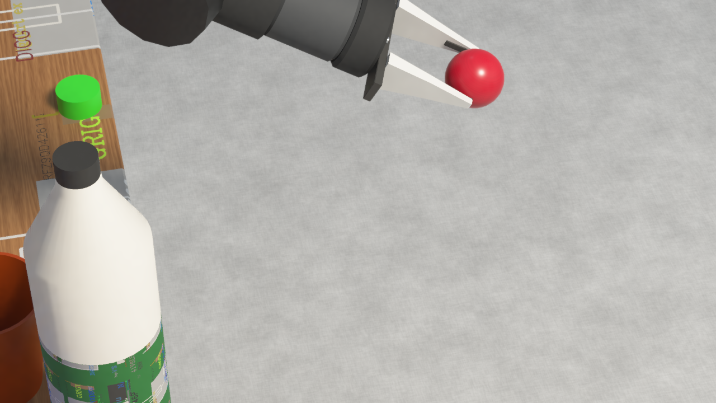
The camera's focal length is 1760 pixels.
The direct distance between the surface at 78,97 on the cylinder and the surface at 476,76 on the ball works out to 20.9 inches.
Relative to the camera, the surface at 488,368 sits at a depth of 93.4 inches.
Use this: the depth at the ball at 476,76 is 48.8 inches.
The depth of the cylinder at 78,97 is 64.7 inches.
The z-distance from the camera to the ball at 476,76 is 48.8 inches.
